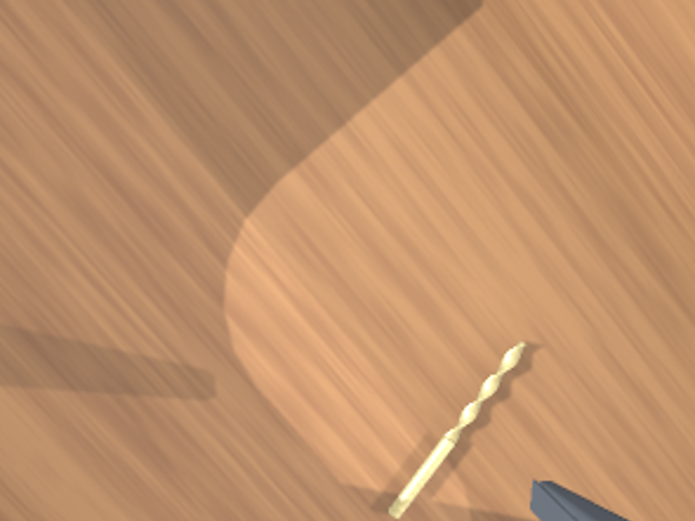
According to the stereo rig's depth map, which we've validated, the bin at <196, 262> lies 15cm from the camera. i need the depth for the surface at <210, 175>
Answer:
14.9cm
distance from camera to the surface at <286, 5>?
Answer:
14.9cm
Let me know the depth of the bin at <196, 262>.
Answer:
15cm
